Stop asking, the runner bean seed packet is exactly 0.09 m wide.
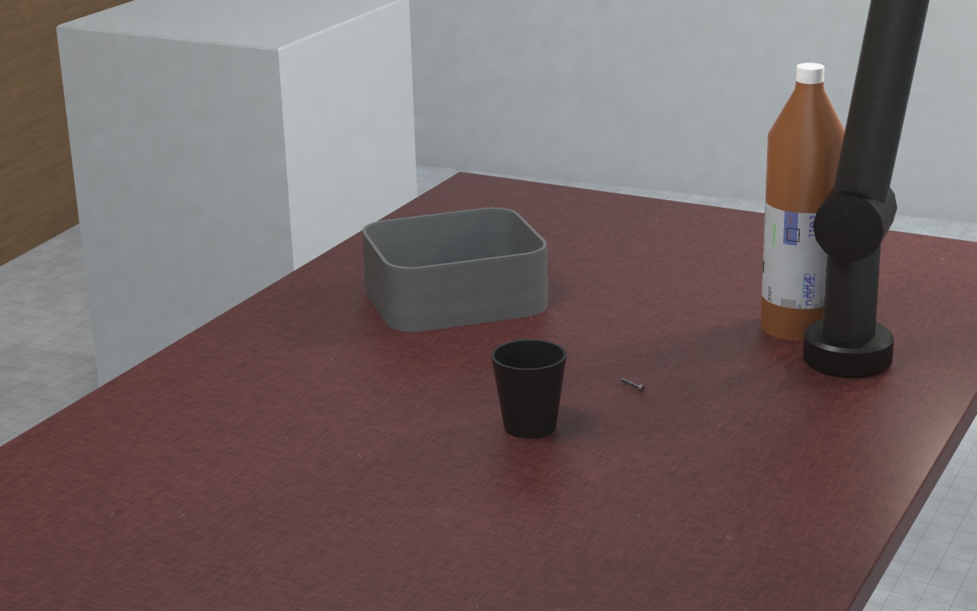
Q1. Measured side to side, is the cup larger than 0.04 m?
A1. yes

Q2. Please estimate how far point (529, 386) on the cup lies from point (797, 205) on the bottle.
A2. 0.4 m or so.

